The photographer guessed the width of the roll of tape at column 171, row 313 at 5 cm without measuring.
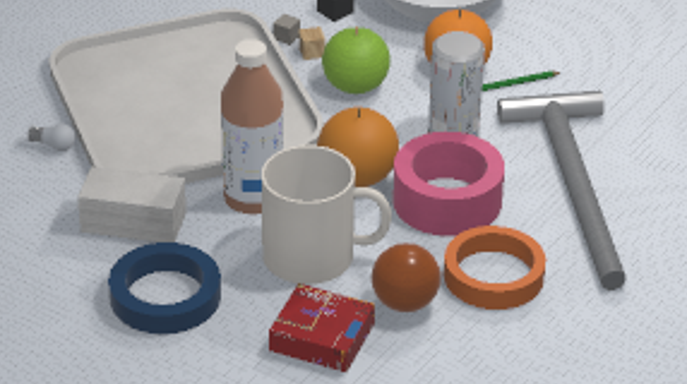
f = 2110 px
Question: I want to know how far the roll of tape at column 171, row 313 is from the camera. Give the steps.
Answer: Physical size: about 10.7 cm
Opposite edges: (109, 288), (219, 288)
Apparent size = 219 - 109 = 110 px
Depth = focal length * physical size / apparent size = 2110 * 10.7 / 110 = 205.2 cm
